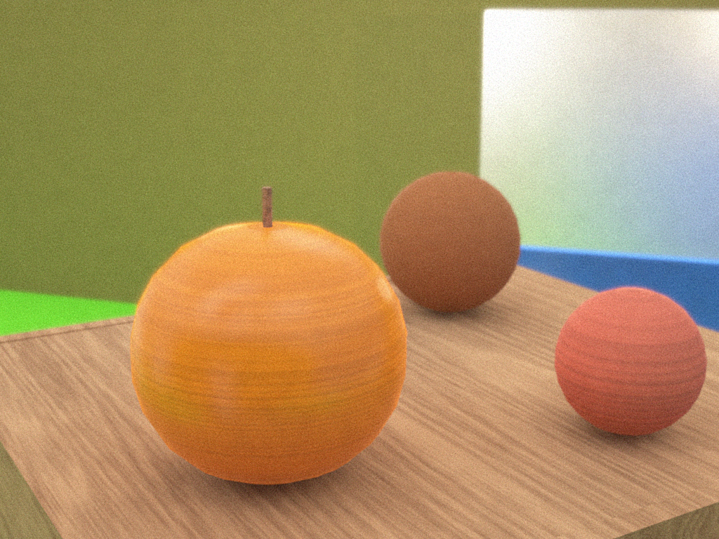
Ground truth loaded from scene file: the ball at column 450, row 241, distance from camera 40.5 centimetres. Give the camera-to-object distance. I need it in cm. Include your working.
Distance = 40.5 cm (as stated)
So the depth is 40.5 cm.
